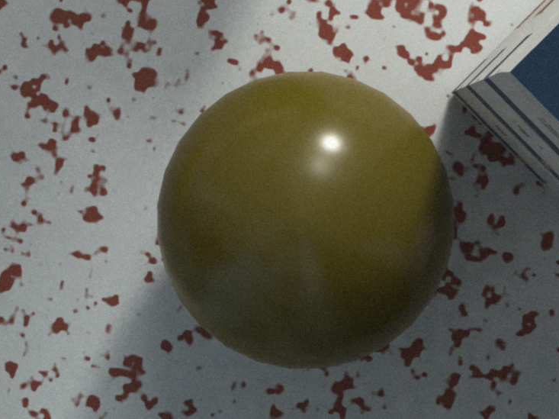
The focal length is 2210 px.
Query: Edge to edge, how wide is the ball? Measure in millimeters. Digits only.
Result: 55
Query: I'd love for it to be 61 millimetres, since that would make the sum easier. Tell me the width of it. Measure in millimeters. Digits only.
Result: 55
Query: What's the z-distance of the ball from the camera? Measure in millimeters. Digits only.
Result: 391
